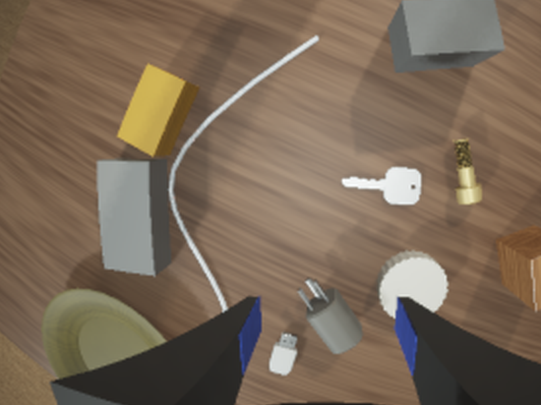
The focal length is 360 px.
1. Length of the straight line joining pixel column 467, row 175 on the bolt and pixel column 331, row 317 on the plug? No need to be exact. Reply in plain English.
Close to 13 cm.
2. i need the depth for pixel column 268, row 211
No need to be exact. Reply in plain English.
26 cm from the camera.
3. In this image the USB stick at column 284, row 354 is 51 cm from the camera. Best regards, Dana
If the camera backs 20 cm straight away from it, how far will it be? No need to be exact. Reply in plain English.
It works out to 71 cm.
